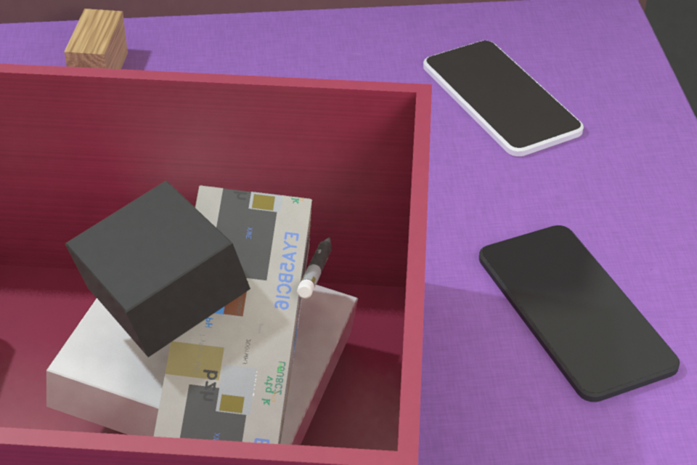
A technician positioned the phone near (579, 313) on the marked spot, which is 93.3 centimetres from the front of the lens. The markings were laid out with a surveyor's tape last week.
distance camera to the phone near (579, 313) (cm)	93.3
